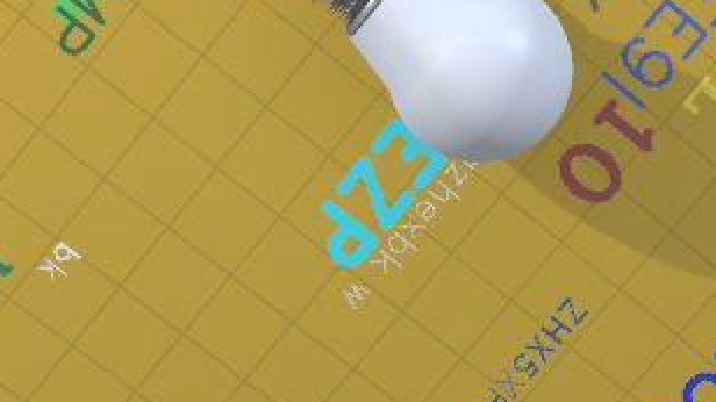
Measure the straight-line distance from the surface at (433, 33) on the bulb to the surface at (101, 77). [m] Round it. about 0.09 metres
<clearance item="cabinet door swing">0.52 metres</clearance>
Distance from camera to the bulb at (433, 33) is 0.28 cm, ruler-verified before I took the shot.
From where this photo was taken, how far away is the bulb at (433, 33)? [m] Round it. I think there's been a mix-up: it looks like 0.28 metres, not 0.28 cm.
